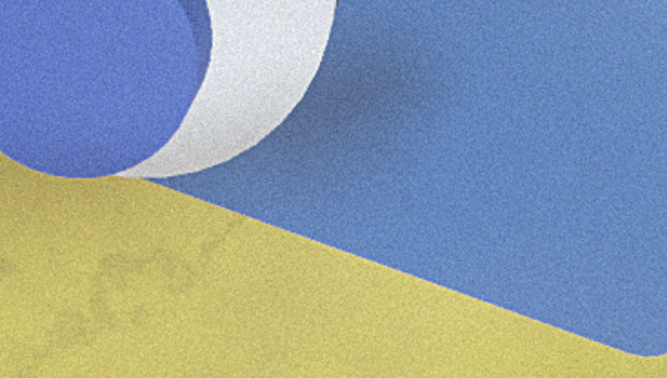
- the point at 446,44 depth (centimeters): 29.7
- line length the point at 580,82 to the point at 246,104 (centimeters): 11.6
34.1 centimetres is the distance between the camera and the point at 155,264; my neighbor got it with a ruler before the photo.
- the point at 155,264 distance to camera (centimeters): 34.1
